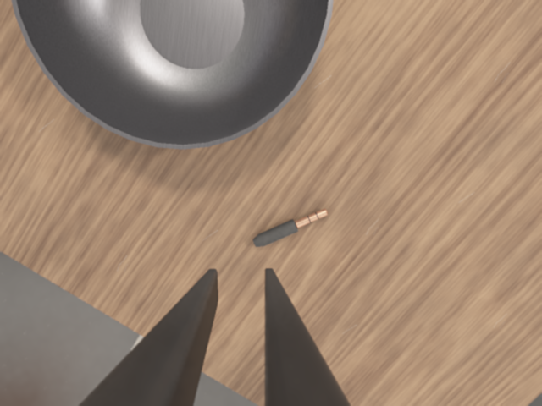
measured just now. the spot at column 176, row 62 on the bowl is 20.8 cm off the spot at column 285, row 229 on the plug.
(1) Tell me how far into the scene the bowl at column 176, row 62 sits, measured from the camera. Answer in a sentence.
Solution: The camera depth at the bowl at column 176, row 62 is 34.4 cm.
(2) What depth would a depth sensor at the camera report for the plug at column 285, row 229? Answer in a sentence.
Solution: Seen from the camera, the plug at column 285, row 229 lies at a depth of 37.6 cm.
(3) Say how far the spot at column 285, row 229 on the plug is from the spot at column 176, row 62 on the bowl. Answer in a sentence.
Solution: The 3D distance between the spot at column 285, row 229 on the plug and the spot at column 176, row 62 on the bowl comes to 20.8 cm.
